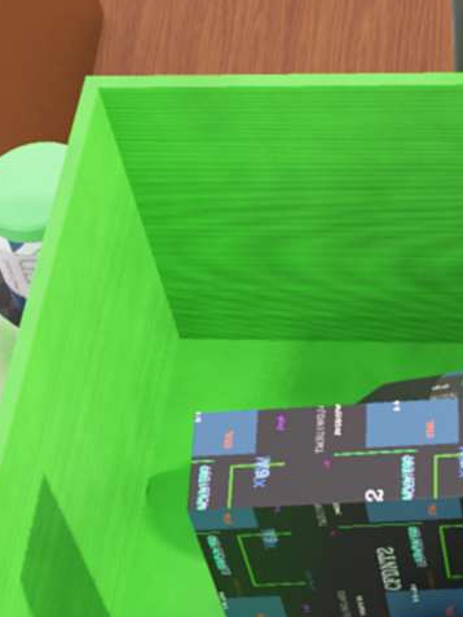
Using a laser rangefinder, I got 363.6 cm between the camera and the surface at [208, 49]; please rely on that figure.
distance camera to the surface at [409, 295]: 154.3 cm
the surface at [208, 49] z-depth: 363.6 cm
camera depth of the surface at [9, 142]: 312.9 cm
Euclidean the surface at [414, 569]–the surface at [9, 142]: 200.2 cm
